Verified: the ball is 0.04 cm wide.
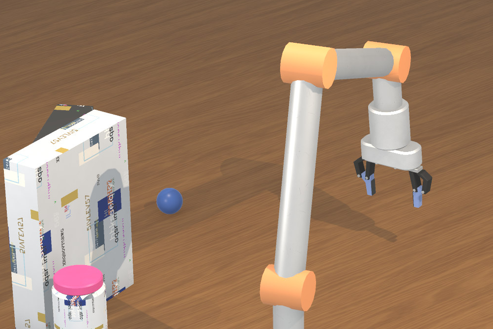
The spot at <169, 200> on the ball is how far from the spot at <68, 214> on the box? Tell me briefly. It's about 0.4 m.
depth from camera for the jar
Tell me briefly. Close to 3.09 m.
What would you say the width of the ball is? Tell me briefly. That 0.04 cm doesn't fit this picture. I'd estimate 0.04 m.
